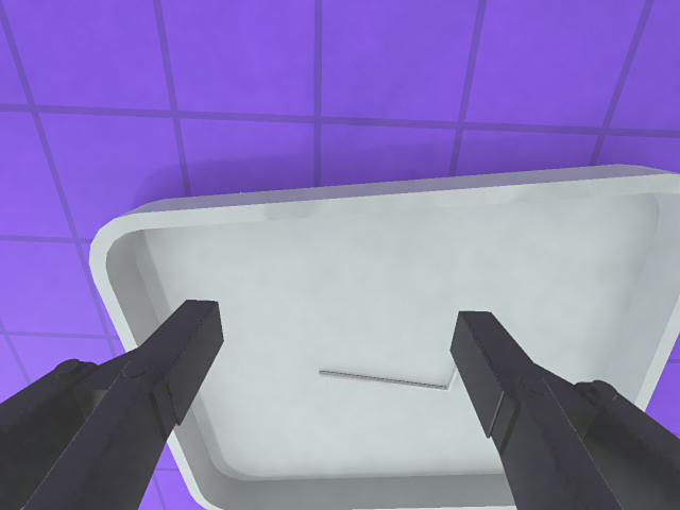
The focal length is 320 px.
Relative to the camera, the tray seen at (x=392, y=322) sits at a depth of 171 mm.
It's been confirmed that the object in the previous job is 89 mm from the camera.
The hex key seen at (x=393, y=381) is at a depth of 185 mm.
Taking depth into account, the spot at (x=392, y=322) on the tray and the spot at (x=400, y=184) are 74 mm apart.
